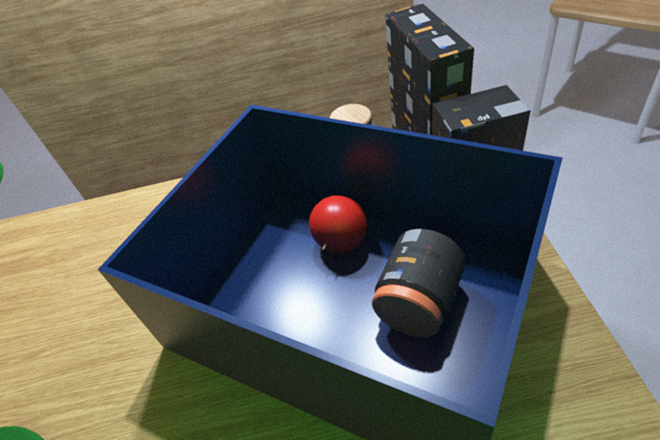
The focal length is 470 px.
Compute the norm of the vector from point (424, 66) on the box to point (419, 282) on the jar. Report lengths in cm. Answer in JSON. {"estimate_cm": 28.2}
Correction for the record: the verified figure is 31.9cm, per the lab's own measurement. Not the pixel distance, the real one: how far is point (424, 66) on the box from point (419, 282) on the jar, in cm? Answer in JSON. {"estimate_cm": 31.9}
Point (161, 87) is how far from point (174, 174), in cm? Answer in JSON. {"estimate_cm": 28.6}
